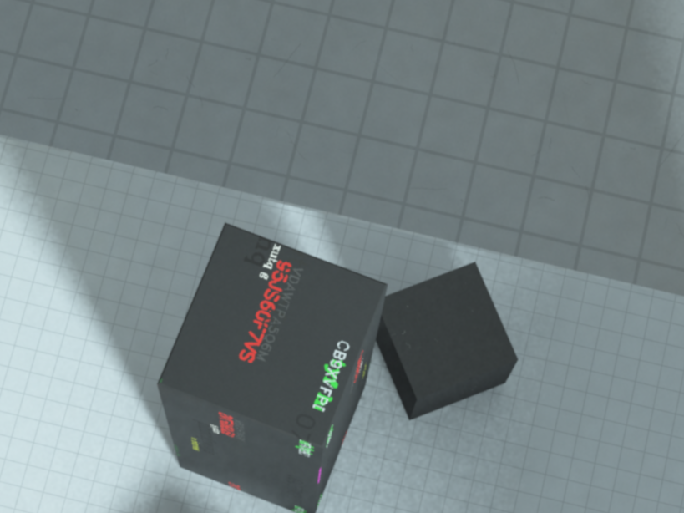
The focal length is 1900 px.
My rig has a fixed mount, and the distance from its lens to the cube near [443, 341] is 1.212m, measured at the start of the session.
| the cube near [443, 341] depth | 1.212m |
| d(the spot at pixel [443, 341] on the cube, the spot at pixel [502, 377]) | 0.061m |
